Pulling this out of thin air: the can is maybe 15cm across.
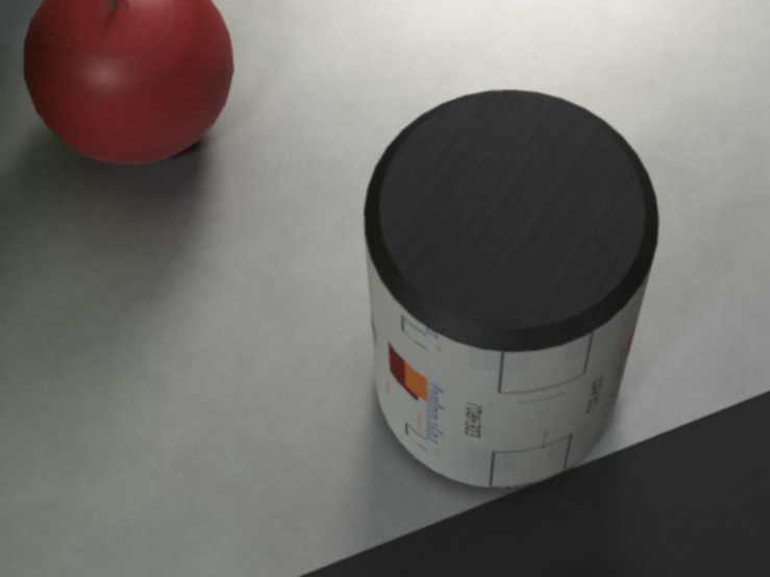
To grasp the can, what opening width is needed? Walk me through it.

Distance from the camera ~ 41.5 cm
Opposite edges: (369, 289), (645, 289)
Apparent span = 645 - 369 = 276 px
Focal length ~ 1670 px
Real span = distance from the camera * apparent span / focal length = 41.5 * 276 / 1670 = 6.9 cm
